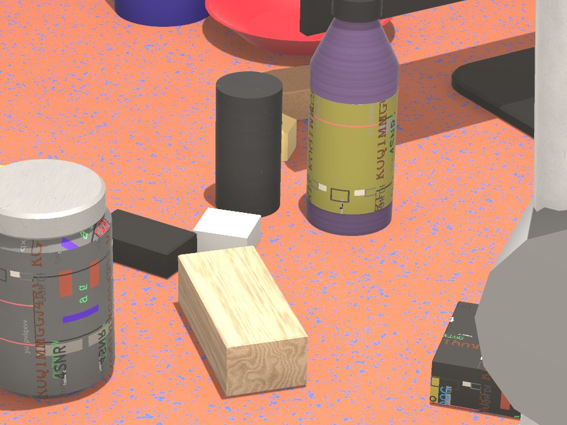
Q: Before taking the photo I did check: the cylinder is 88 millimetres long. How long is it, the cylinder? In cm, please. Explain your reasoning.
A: Actual size ~ 8.8 cm (from the question)
So the length is 8.8 cm.
